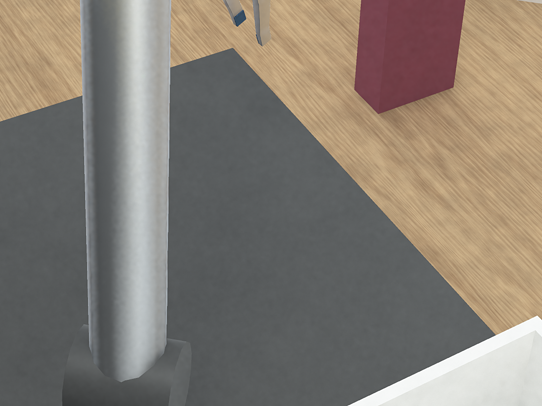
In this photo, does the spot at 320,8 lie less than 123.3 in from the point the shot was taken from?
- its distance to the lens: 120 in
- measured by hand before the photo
Yes

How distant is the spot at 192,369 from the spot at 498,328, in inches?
About 47.1 in

